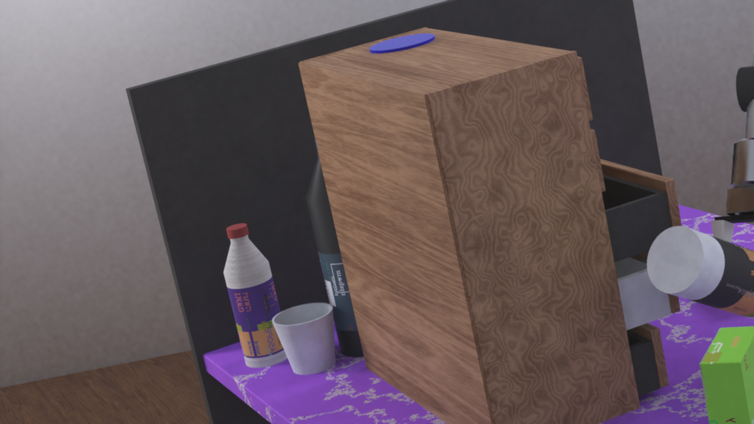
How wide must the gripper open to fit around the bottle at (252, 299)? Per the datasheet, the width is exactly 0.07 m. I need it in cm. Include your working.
Actual span = 7.0 cm (from the question)
Answer: 7.0 cm
